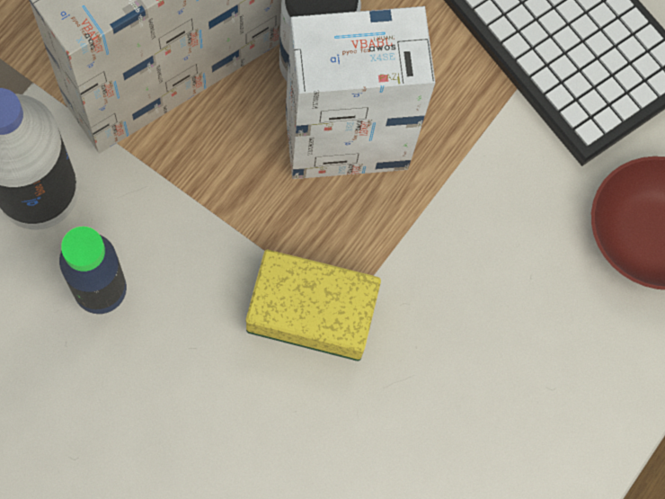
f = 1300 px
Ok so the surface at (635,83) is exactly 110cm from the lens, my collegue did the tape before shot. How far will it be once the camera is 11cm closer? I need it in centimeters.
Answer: It works out to 99cm.
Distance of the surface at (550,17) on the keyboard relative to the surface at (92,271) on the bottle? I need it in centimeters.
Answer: I get 45cm.
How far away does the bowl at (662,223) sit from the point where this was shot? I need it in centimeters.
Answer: The camera is 107.9cm from the bowl at (662,223).
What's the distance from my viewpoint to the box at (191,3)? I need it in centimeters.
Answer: The depth is 94.6cm.
